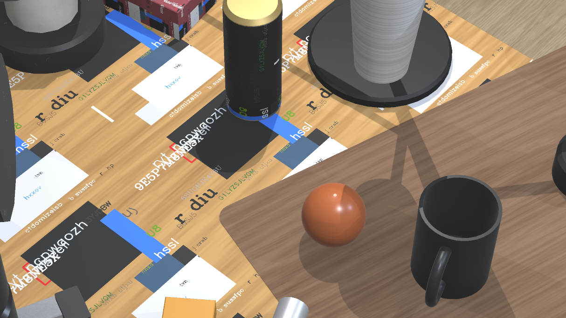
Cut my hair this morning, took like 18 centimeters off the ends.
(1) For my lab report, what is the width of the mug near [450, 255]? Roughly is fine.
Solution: About 7 centimeters
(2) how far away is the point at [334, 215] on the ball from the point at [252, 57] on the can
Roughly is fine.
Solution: About 17 centimeters
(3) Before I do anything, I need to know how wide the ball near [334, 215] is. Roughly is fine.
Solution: About 6 centimeters
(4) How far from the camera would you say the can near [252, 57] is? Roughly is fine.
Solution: About 122 centimeters
